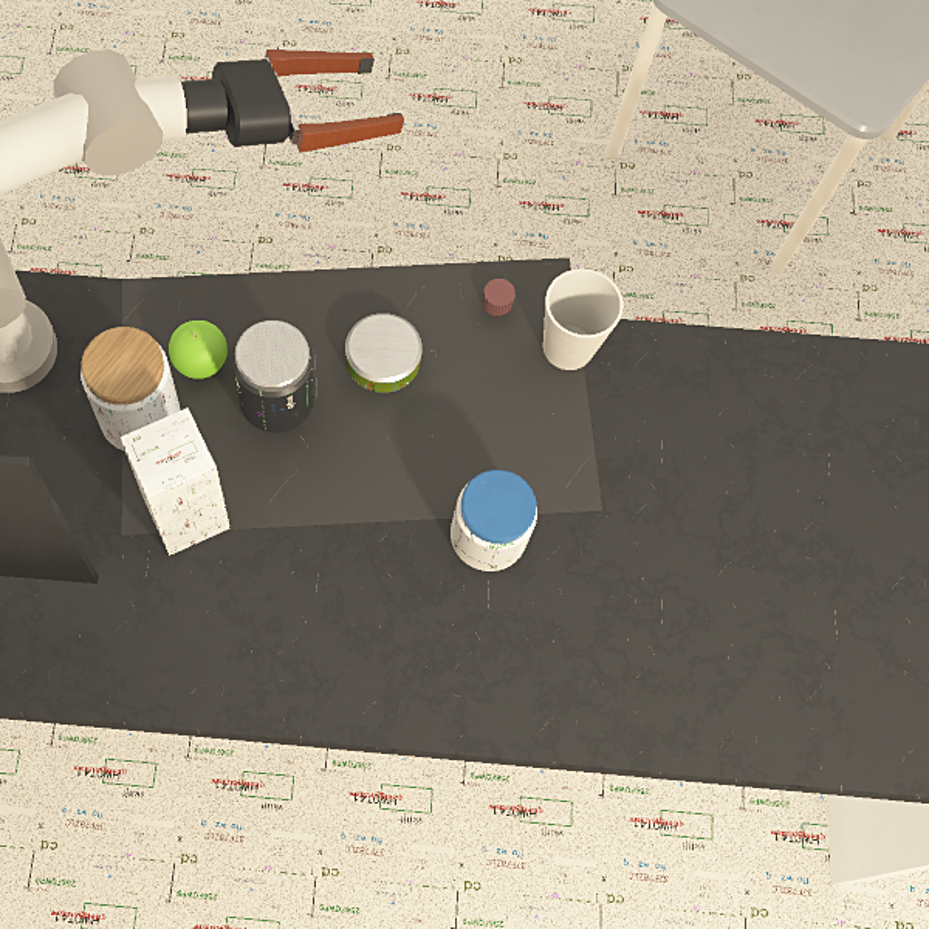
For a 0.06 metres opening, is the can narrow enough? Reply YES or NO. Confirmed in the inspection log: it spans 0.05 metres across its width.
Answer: YES
